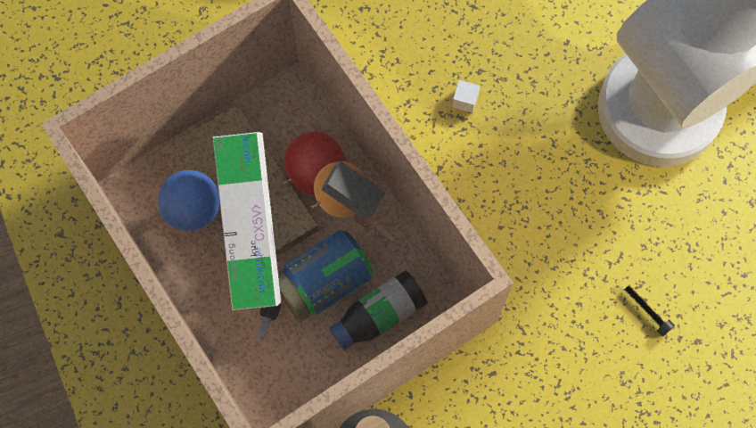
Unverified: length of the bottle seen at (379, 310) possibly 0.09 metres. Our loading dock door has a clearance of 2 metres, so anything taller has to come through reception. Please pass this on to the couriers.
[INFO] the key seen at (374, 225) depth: 1.32 metres
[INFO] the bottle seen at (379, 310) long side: 0.11 metres
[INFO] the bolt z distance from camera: 1.28 metres
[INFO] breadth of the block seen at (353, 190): 0.04 metres
